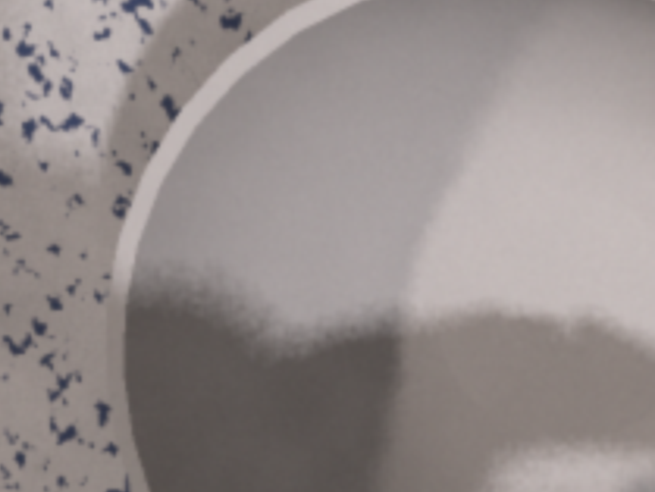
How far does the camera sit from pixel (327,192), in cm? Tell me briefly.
Roughly 18cm.
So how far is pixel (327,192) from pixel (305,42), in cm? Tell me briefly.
Straight line: 4cm.
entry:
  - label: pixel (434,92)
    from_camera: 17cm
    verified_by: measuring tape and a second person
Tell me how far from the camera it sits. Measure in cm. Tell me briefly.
Using the given value, 17cm.
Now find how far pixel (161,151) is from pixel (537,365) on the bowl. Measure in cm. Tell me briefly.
Straight line: 8cm.
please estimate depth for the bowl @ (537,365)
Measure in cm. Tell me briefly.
Depth: 18.7cm.
